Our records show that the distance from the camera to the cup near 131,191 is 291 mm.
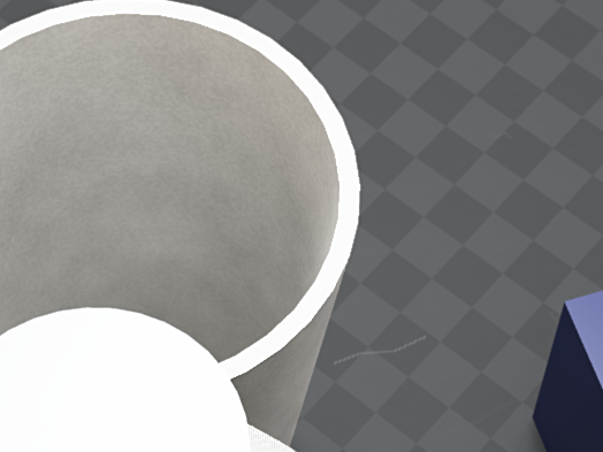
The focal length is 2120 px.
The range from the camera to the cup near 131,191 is 291 mm.
